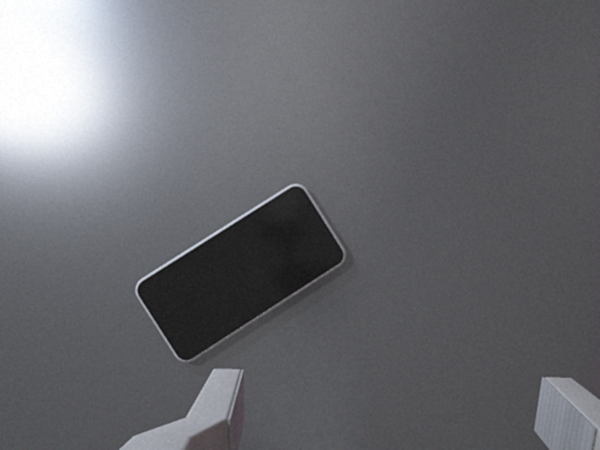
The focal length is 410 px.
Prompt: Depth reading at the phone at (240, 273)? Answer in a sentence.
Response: The camera is 11.4 inches from the phone at (240, 273).

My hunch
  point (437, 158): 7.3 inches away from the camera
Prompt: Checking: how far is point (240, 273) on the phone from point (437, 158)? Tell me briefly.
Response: Roughly 6.6 inches.

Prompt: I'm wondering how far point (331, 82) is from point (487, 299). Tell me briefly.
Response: Roughly 7.8 inches in a straight line.

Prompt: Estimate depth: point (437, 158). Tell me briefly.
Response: Maybe 12 inches.

